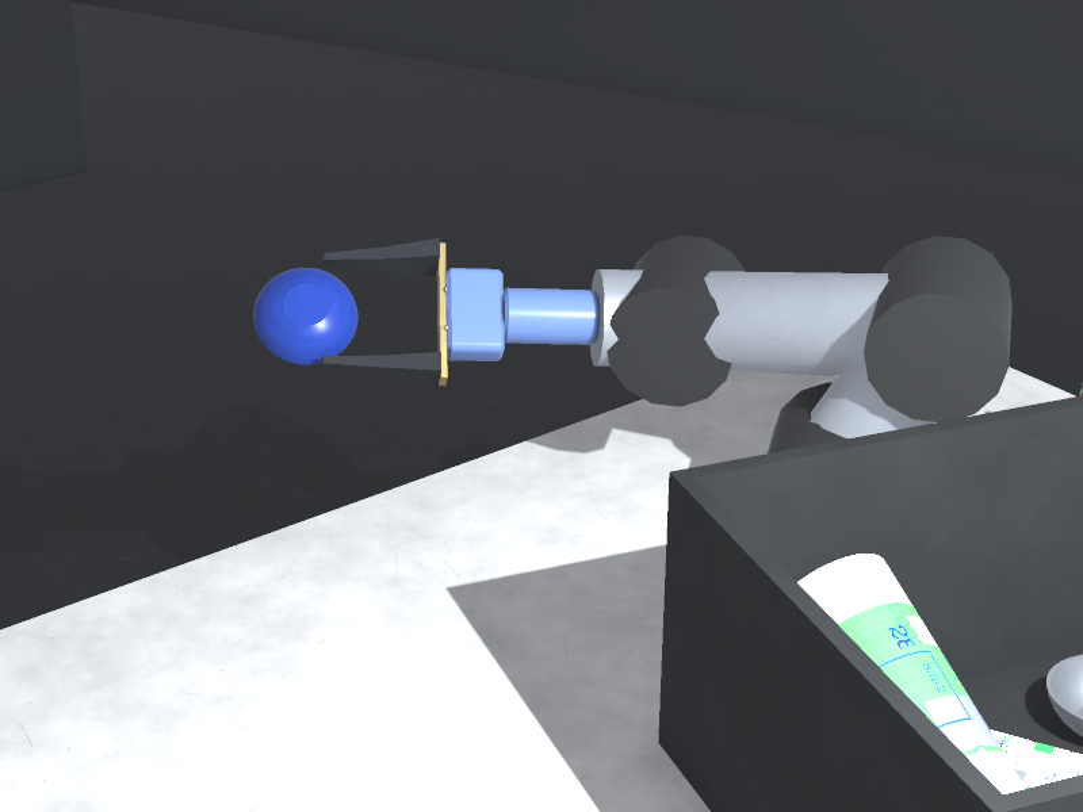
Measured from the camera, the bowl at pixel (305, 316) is 6 ft away.
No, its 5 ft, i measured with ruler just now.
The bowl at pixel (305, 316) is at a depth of 5 ft.
